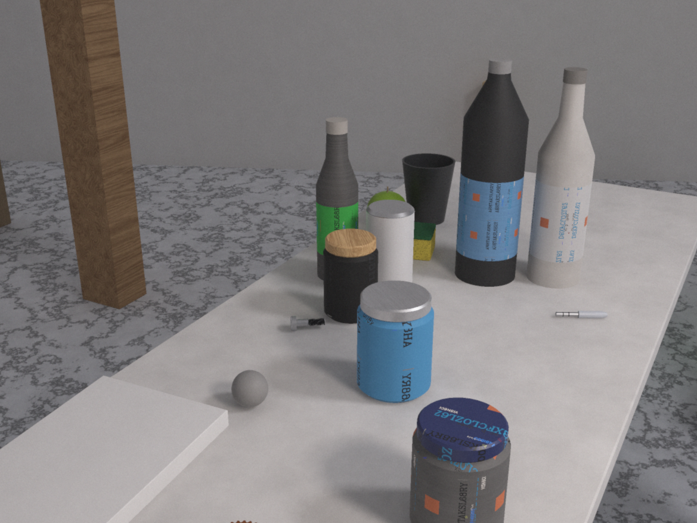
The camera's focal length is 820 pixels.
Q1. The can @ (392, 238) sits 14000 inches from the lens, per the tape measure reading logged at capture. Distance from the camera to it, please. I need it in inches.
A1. I think there's been a mix-up: it looks like 43.3 inches, not 14000 inches.

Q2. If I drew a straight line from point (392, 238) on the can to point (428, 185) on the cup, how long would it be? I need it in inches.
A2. Estimated: 10.9 inches.

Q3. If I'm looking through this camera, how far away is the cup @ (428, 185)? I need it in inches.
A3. Somewhere near 53.2 inches.

